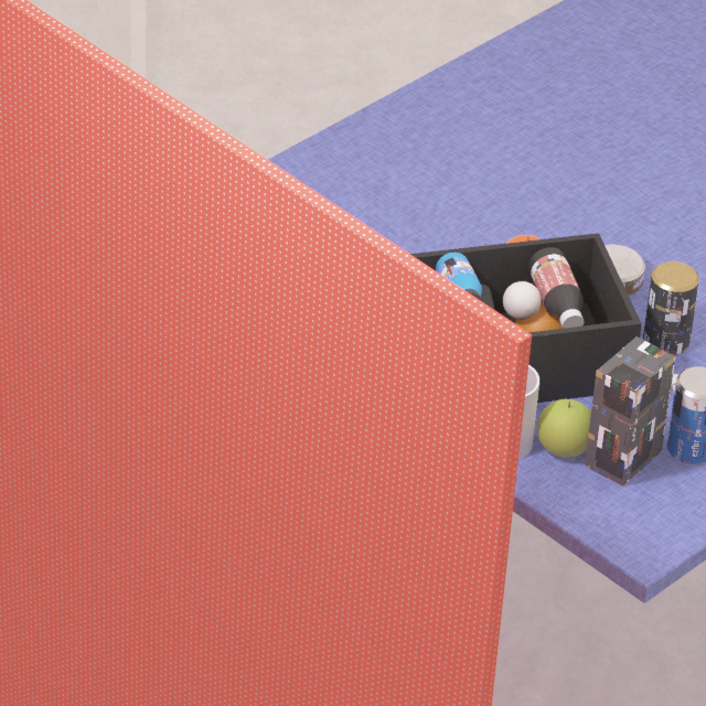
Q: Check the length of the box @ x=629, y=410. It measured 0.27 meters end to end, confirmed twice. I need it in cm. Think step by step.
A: Physical size ≈ 27.0 cm (your figure)
So the length is 27.0 cm.
